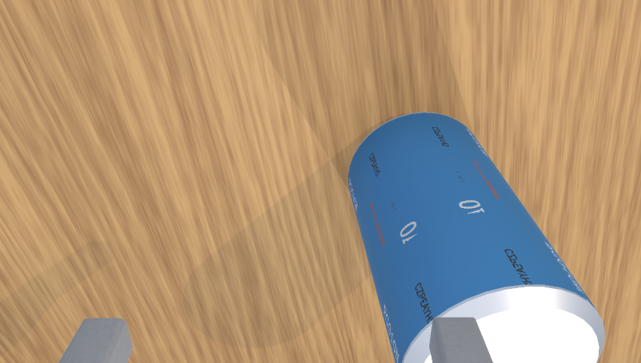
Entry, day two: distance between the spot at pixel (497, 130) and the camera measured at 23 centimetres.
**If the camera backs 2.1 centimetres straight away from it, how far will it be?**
25.1 centimetres

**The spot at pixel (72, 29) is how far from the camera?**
19 centimetres

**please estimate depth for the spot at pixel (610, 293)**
29.2 centimetres

